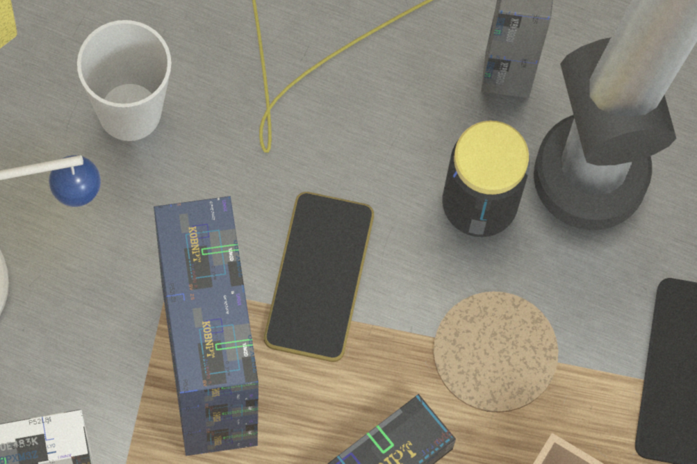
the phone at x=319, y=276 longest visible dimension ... 0.14 m
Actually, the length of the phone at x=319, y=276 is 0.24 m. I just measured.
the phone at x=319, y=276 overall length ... 0.24 m
